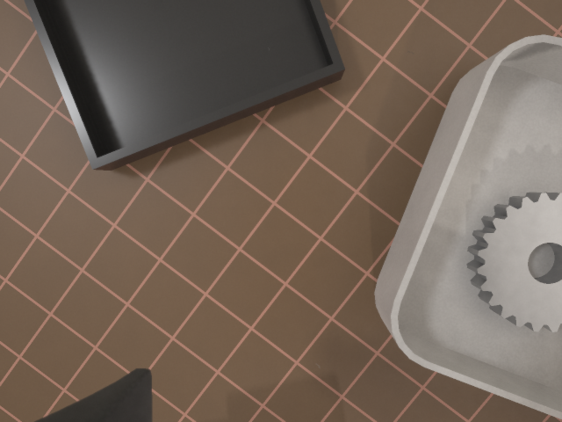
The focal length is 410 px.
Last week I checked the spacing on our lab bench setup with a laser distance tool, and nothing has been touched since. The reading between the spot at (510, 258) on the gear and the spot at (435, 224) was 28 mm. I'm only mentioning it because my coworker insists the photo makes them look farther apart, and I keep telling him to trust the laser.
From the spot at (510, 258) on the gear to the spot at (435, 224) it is 28 mm.
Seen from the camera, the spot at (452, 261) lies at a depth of 161 mm.
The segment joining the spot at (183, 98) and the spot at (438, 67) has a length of 99 mm.
